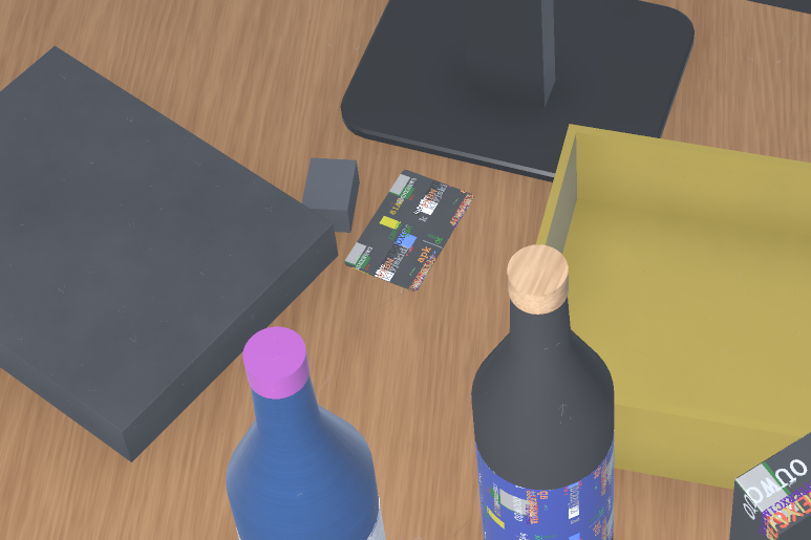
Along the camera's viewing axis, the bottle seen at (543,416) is 1.141m out.
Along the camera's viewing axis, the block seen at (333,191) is 1.46m out.
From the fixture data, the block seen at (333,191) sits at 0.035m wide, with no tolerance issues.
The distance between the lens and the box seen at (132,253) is 1.407m.
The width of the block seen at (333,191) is 0.035m.
